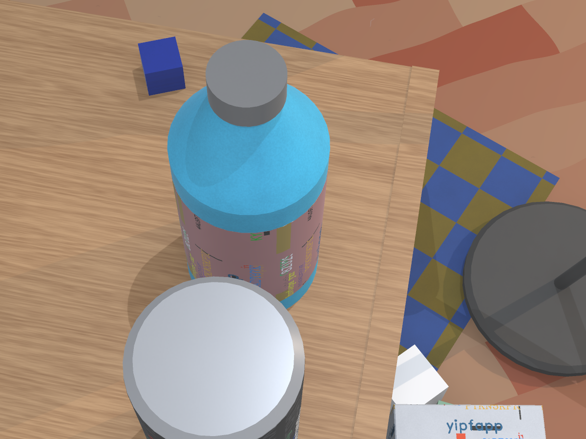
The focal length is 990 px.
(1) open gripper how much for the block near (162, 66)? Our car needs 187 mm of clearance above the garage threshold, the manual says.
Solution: roughly 21 mm
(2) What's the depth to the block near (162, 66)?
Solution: roughly 536 mm
